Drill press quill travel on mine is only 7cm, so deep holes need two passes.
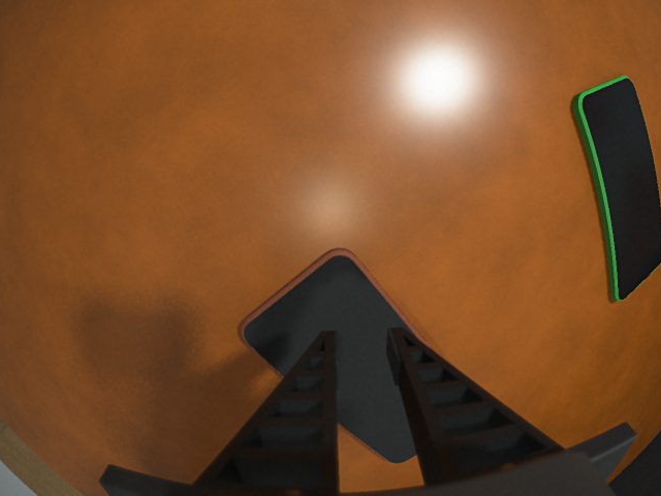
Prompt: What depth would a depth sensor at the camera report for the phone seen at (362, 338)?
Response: Roughly 15.7cm

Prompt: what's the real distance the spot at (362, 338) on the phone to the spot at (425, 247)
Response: Roughly 5.6cm

